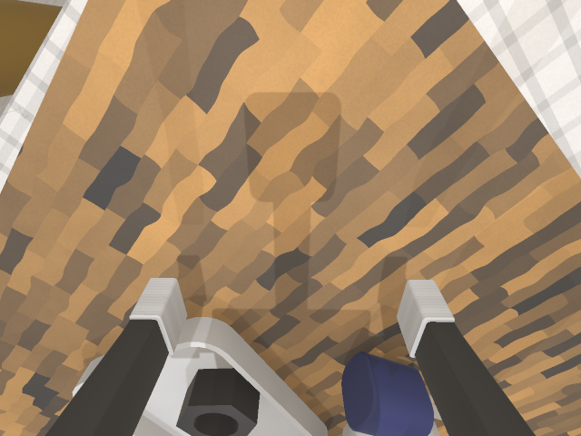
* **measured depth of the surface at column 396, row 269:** 13.9 centimetres
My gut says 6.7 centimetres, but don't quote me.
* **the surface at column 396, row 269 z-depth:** 13.9 centimetres
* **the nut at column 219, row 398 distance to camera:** 15.8 centimetres
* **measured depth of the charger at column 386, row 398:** 14.2 centimetres
